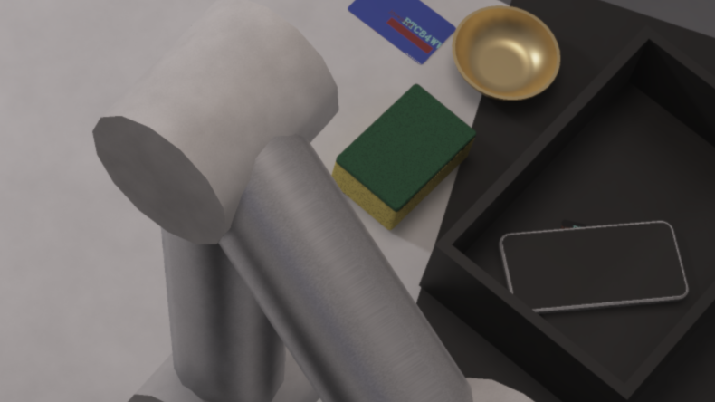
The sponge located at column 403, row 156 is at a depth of 2.06m.
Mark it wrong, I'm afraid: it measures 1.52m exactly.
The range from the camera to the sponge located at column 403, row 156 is 1.52m.
